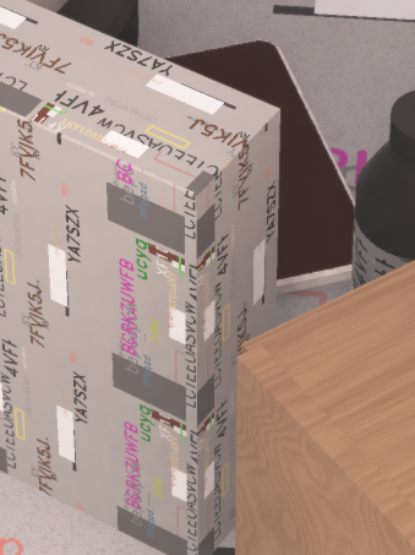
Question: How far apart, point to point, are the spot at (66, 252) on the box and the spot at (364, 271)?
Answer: 6.2 inches

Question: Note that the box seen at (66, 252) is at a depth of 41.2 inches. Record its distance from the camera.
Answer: 41.2 inches

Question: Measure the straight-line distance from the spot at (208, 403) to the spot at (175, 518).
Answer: 2.5 inches

